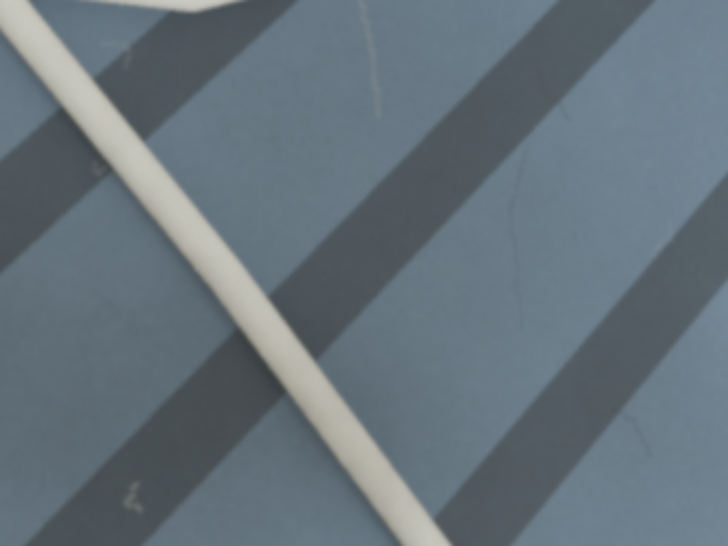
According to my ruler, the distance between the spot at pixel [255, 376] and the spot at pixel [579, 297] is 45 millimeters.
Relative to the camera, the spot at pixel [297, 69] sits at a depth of 160 millimeters.
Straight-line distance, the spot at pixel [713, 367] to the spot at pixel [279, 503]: 62 millimeters.
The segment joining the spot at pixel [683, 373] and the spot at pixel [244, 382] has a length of 60 millimeters.
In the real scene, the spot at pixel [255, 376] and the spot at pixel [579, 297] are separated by 45 millimeters, point to point.
